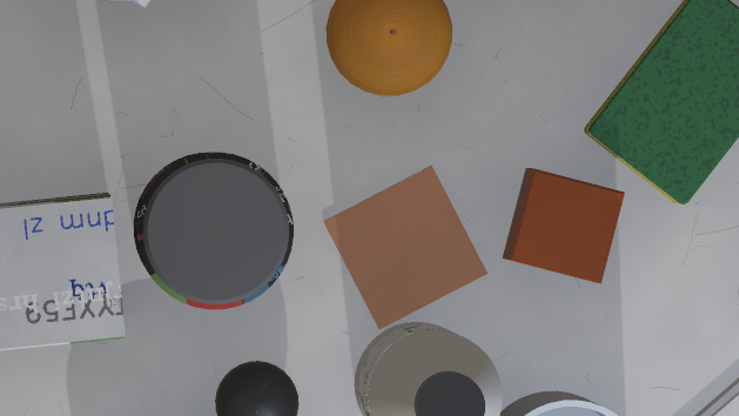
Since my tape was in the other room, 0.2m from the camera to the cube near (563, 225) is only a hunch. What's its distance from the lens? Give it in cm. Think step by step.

Actual size ~ 4.8 cm
Edge pixels: (515, 212), (613, 238)
Size in pixels = sqrt((613 - 515)**2 + (238 - 212)**2) = 101 px
Focal length ~ 5350 px
Distance from the camera = focal length * actual size / size in pixels = 5350 * 4.8 / 101 = 254.3 cm
